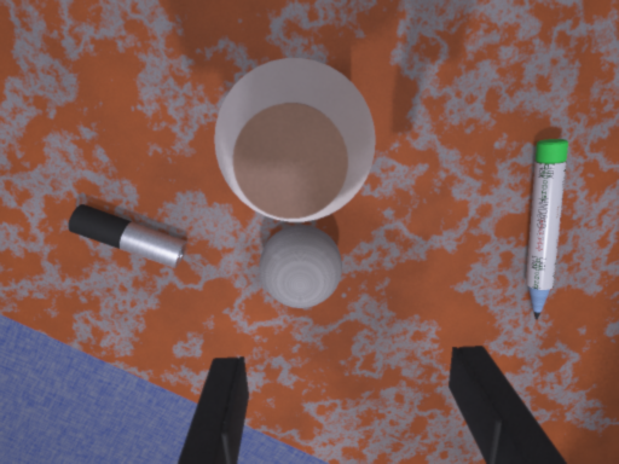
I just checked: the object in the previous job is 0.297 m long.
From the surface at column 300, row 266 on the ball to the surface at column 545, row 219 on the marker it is 0.15 m.
